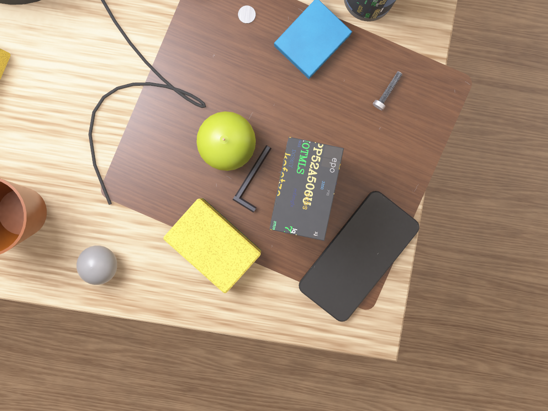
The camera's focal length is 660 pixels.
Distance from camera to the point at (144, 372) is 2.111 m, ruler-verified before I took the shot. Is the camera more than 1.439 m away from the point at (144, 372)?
yes
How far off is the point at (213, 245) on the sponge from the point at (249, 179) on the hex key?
It comes to 0.129 m.
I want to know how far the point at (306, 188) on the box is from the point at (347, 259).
It comes to 0.233 m.
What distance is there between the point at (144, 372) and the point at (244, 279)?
I get 1.123 m.
